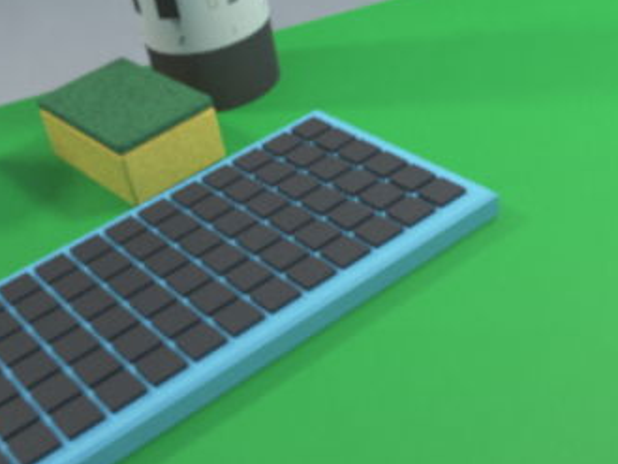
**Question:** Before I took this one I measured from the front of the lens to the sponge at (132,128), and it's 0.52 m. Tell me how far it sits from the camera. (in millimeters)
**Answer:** 520 mm

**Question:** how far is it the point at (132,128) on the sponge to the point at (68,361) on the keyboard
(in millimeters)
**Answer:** about 151 mm

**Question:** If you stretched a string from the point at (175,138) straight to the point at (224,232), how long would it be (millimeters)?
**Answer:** about 82 mm

